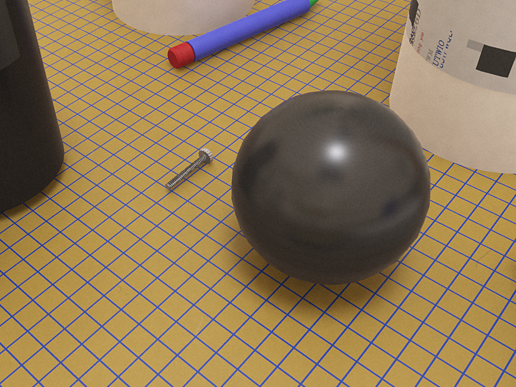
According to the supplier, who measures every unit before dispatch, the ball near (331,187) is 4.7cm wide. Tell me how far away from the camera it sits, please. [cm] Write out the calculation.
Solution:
True size = 4.7 cm (from the question)
Edges: (231, 187), (430, 187)
Apparent size = 430 - 231 = 199 px
Focal length ≈ 600 px
Distance from the camera = focal length · true size / apparent size = 600 · 4.7 / 199 = 14.2 cm
